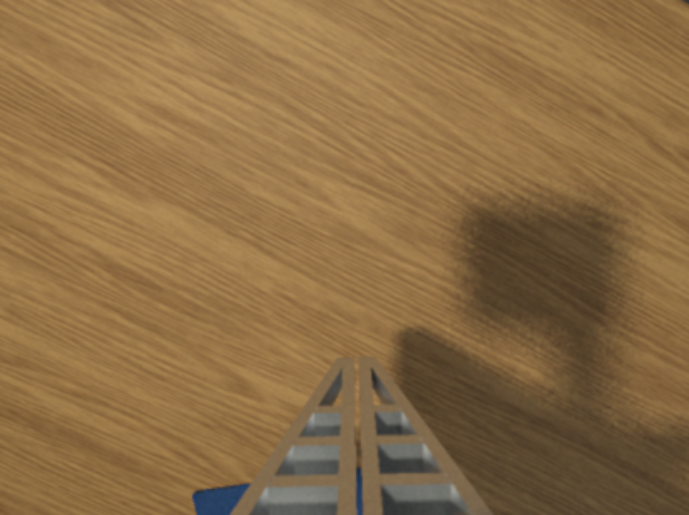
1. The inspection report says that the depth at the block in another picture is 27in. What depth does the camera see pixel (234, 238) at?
9.6in.
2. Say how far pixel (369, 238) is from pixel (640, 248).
Just about 4.7in.
